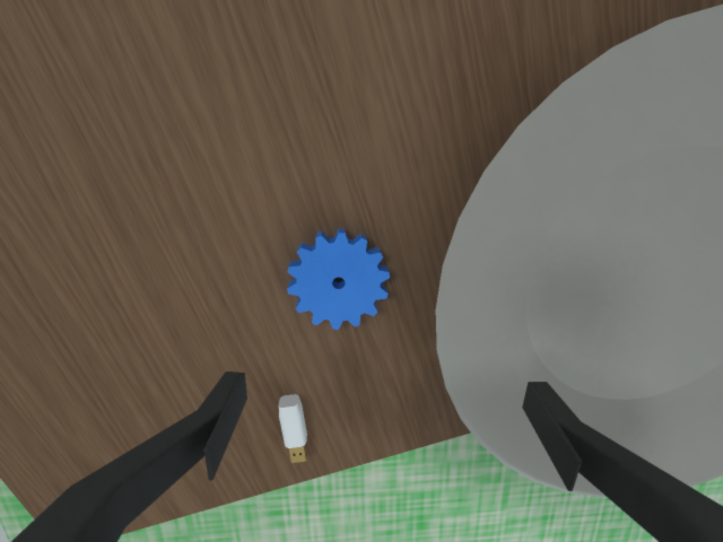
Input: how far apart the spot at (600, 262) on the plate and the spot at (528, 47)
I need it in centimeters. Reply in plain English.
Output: approx 10.6 centimetres
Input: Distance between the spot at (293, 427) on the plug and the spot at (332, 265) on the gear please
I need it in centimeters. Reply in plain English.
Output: Straight line: 9 centimetres.
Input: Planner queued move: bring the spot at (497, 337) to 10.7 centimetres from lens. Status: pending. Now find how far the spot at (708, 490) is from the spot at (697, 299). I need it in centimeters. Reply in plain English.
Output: Straight line: 15 centimetres.
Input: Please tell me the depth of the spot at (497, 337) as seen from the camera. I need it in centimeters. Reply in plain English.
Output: It's about 19.4 centimetres away.
